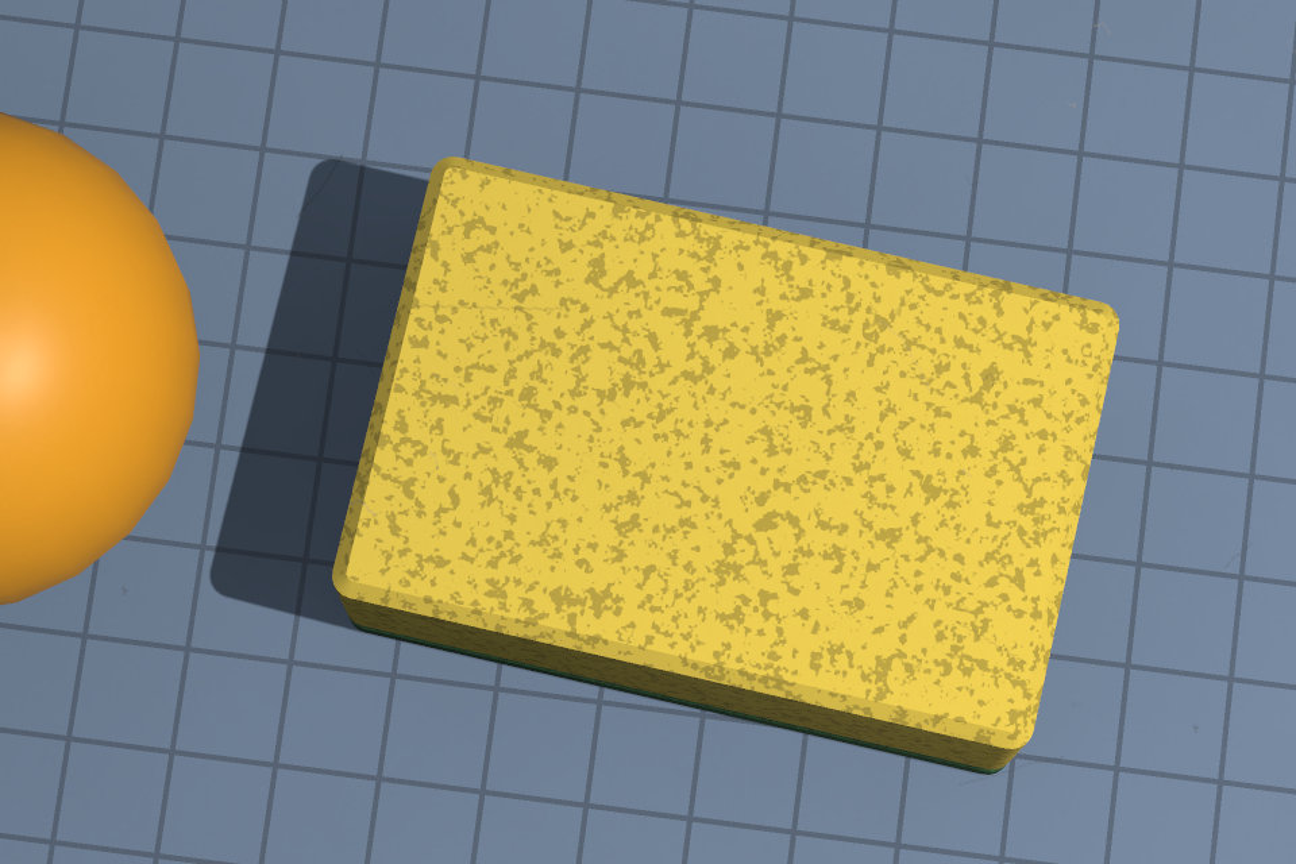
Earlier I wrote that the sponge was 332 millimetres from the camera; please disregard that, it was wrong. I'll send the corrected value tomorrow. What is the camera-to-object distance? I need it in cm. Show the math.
True size ~ 9.5 cm
Edge pixels: (378, 387), (1072, 545)
Size in the image = sqrt((1072 - 378)**2 + (545 - 387)**2) = 712 px
Focal length ~ 4050 px
Distance from the camera = focal length * true size / size in the image = 4050 * 9.5 / 712 = 54.0 cm
